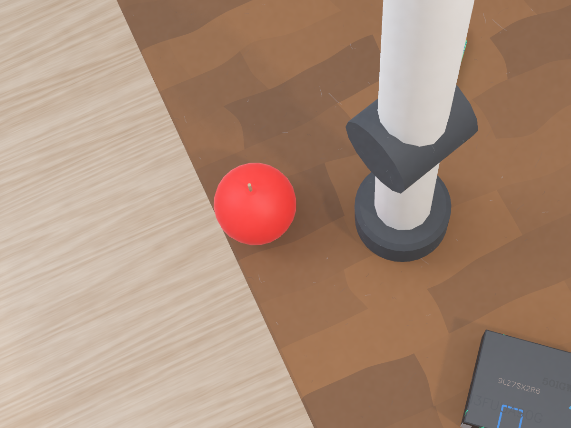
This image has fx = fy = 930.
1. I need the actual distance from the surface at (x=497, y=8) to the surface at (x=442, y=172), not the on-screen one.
159 mm
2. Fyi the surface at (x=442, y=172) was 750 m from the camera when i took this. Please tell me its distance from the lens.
About 748 mm, going by the photo. Is 750 m a typo?
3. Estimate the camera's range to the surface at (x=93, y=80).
1566 mm
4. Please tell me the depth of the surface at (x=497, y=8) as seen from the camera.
796 mm
